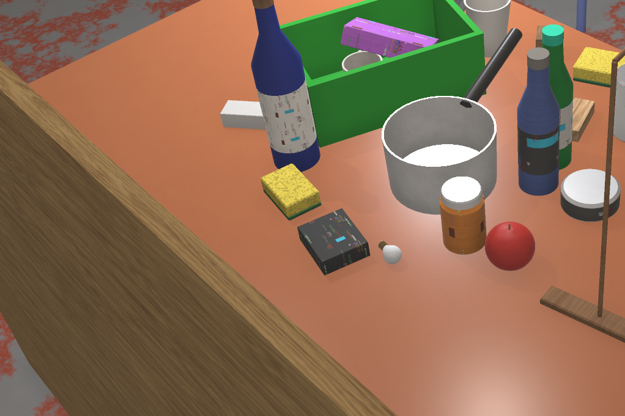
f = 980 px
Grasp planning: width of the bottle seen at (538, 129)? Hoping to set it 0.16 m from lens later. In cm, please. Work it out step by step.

Depth ≈ 138.4 cm
Edge pixels: (517, 121), (559, 121)
Span in the image = 559 - 517 = 42 px
True span = depth * span in the image / focal length = 138.4 * 42 / 980 = 5.9 cm
